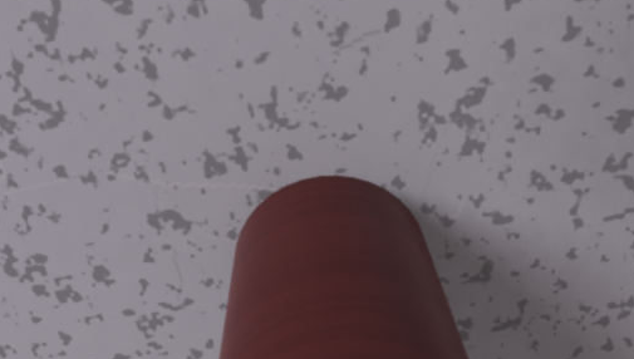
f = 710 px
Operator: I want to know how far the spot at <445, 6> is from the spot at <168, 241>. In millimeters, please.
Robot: 82 mm
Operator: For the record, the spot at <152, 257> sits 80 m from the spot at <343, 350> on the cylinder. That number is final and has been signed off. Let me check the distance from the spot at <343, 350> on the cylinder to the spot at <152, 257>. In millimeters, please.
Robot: 80 m can't be right. It looks like about 80 mm.
